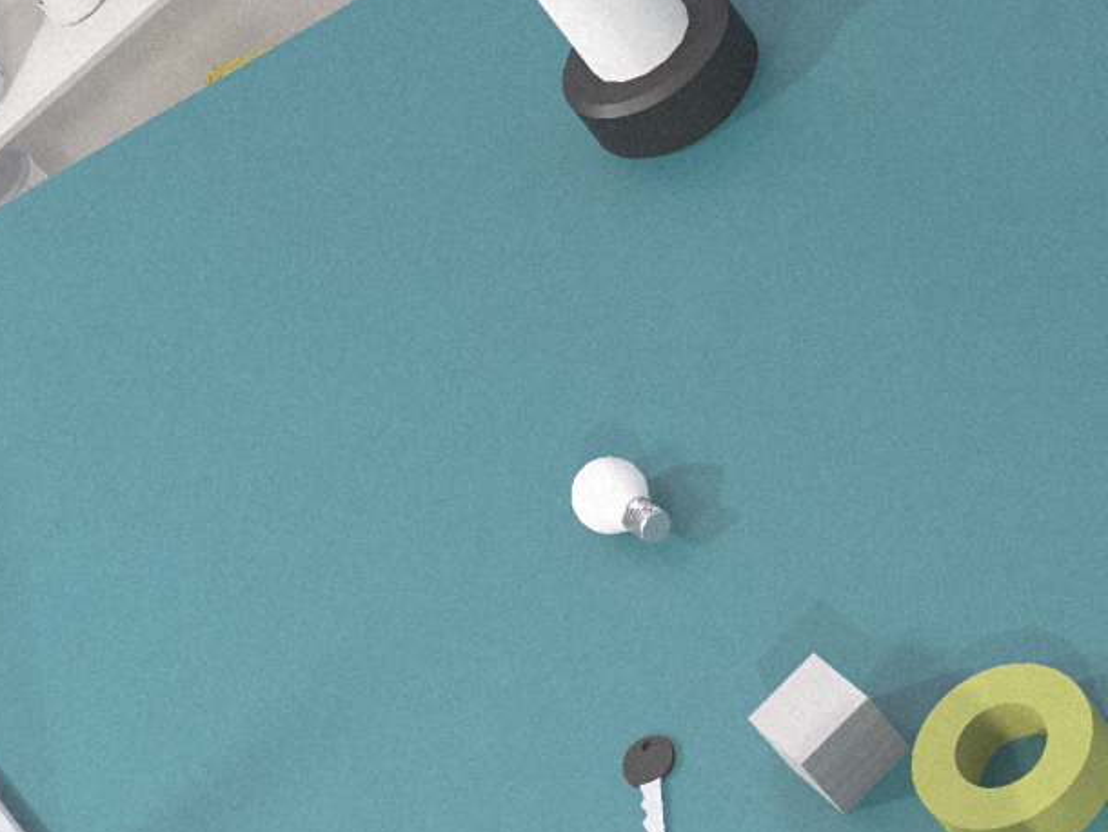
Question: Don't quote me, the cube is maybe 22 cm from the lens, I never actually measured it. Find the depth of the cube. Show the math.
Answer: True size: about 4.4 cm
Opposite edges: (782, 685), (877, 780)
Apparent size = sqrt((877 - 782)^2 + (780 - 685)^2) = 134 px
Focal length: about 3070 px
Depth = focal length * true size / apparent size = 3070 * 4.4 / 134 = 100.8 cm
